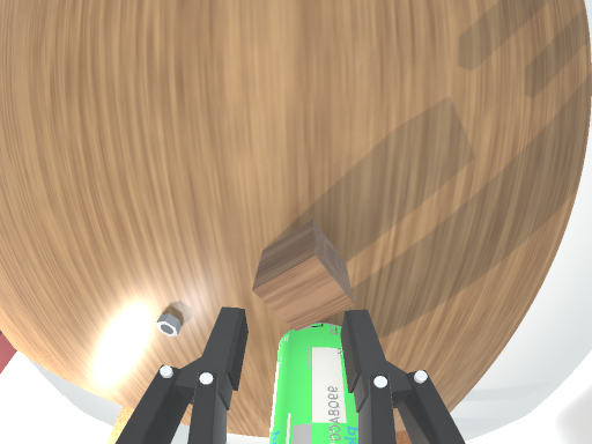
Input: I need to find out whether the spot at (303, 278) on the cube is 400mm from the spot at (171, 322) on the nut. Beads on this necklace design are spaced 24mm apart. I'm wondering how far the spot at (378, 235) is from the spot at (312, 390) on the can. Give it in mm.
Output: They're about 106mm apart.
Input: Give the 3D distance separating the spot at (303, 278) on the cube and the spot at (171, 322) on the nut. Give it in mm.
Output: Looks like 143mm.
